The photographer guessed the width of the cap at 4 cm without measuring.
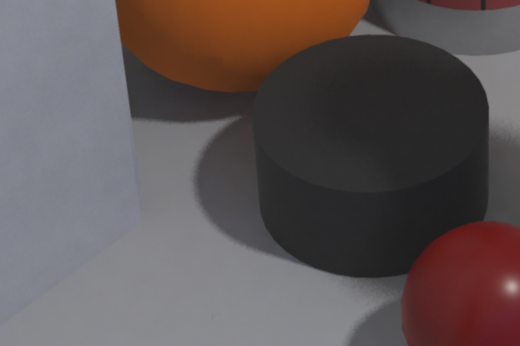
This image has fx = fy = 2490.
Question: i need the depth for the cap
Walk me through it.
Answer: Physical span ≈ 5.5 cm
Edges: (255, 155), (488, 155)
Span in the image = 488 - 255 = 233 px
Depth = focal length × physical span / span in the image = 2490 × 5.5 / 233 = 58.8 cm
